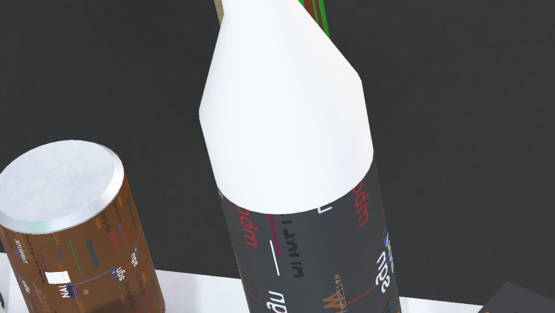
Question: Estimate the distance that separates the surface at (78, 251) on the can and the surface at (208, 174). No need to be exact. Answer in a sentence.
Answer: It comes to 145 centimeters.

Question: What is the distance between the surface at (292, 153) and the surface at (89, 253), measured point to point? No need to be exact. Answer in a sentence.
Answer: The distance is about 17 centimeters.

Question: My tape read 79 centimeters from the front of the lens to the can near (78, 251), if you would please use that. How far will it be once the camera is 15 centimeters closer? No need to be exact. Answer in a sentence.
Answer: That comes to 64 centimeters.

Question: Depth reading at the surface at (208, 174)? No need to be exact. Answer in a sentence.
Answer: It's 223 centimeters away.

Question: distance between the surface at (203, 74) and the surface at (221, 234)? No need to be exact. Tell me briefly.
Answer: Straight line: 39 centimeters.

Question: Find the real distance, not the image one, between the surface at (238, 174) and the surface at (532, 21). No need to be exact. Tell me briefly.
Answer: 176 centimeters

